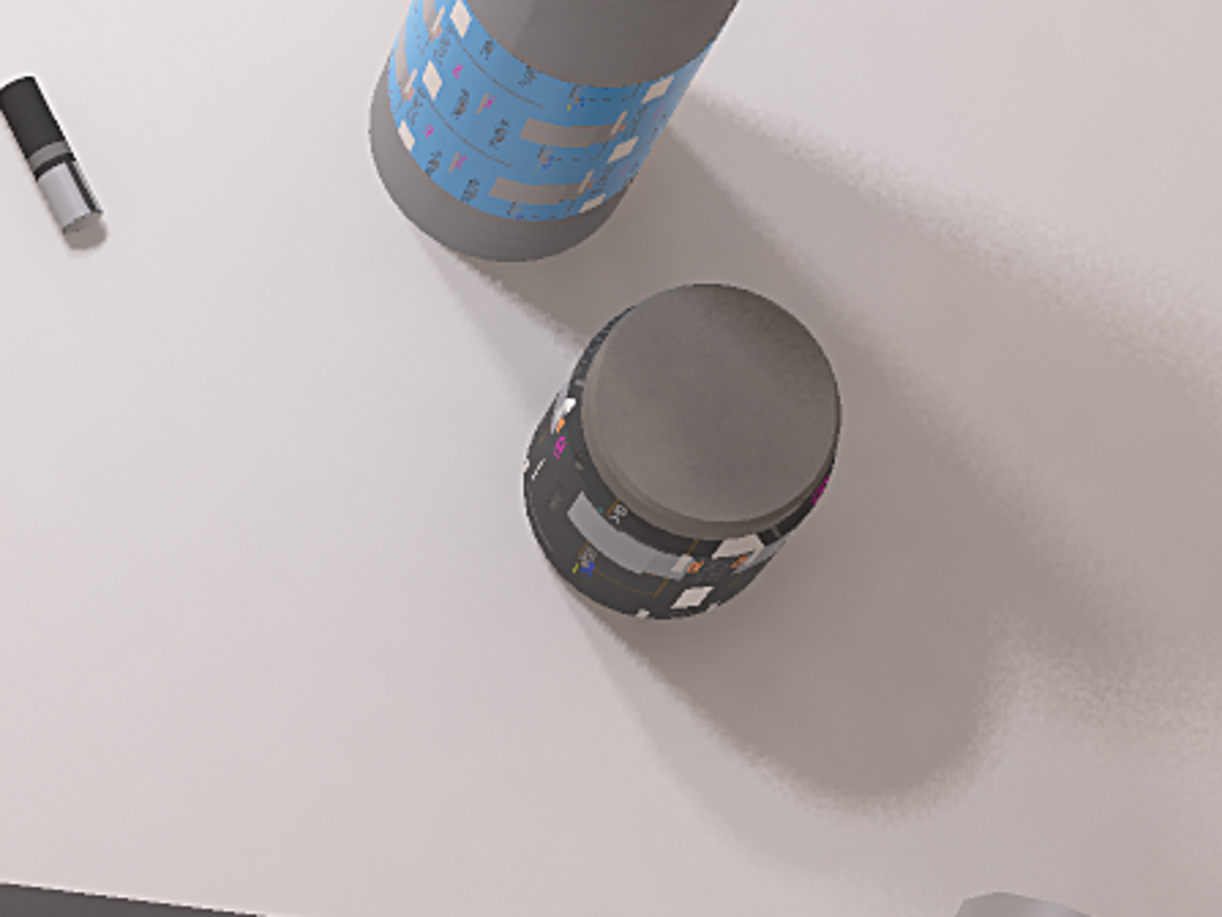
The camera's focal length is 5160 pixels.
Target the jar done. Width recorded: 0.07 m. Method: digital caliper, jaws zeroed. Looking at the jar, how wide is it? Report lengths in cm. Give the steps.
Real size ≈ 7.0 cm (given)
There's nothing to calculate: the width is 7.0 cm.
